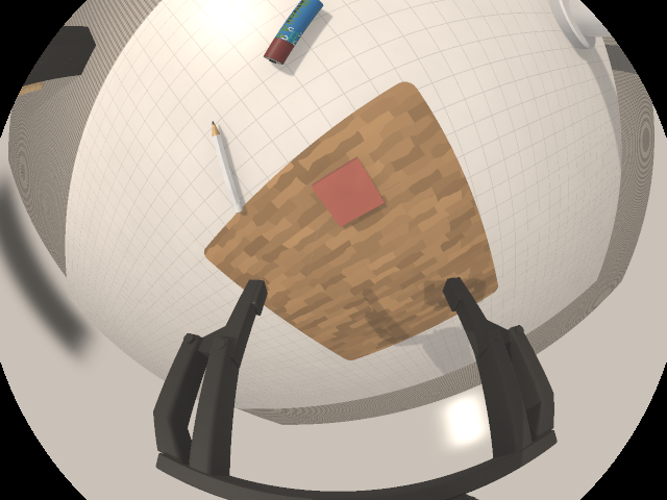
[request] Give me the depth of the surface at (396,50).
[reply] The camera is 12.2 cm from the surface at (396,50).
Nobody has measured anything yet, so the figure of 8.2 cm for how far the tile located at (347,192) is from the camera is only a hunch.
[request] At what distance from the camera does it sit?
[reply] Roughly 18.8 cm from the viewpoint.
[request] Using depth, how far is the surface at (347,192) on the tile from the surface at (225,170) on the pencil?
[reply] About 11.4 cm apart.
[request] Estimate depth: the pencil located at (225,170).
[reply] Approximately 17.4 cm.
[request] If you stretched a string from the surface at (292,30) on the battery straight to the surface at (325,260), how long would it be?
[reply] Estimated: 22.5 cm.
